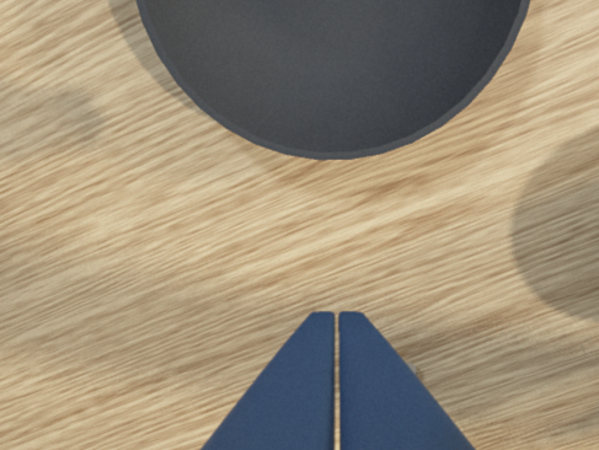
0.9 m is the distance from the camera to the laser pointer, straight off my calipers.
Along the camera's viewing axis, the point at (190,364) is 0.29 m out.
